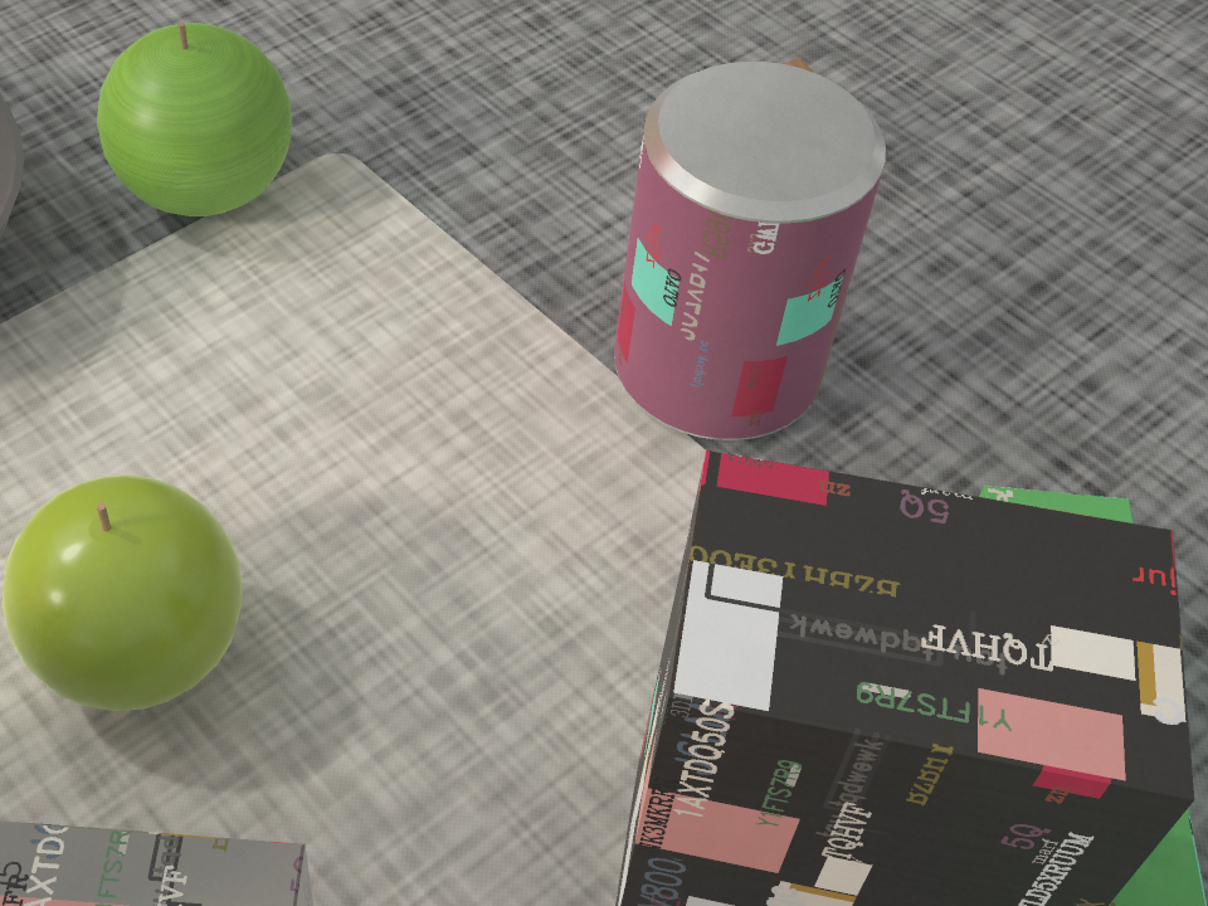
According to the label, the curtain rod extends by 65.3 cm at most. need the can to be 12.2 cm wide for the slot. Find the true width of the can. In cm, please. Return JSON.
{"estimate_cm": 7.1}
